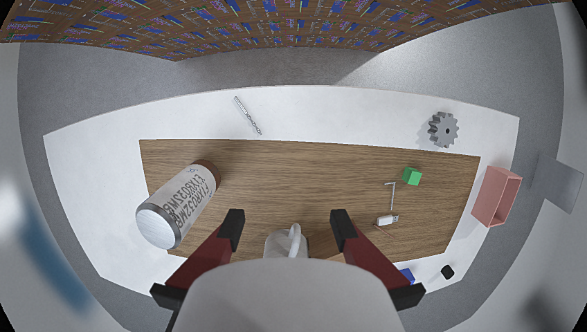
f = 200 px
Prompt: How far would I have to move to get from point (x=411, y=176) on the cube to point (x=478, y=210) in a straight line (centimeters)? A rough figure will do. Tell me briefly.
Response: Point (x=411, y=176) on the cube and point (x=478, y=210) are 24 centimetres apart.

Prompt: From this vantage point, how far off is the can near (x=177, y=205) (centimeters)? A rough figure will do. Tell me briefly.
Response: The can near (x=177, y=205) sits 16 centimetres from the camera.

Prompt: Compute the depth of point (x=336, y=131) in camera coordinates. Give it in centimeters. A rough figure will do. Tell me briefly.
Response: The distance from the camera to point (x=336, y=131) is 26 centimetres.

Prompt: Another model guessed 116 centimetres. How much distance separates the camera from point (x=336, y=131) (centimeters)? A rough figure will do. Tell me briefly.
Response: Point (x=336, y=131) sits 26 centimetres from the camera.

